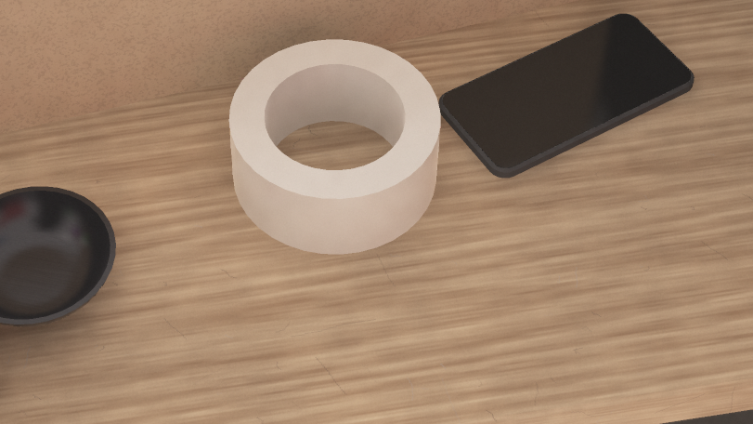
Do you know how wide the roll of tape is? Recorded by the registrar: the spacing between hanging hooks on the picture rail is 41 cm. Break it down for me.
Distance from the camera ≈ 85.4 cm
Opposite edges: (231, 142), (437, 151)
Size in the image = √((437 - 231)² + (151 - 142)²) = 206 px
Focal length ≈ 1610 px
Real size = distance from the camera × size in the image / focal length = 85.4 × 206 / 1610 = 10.9 cm
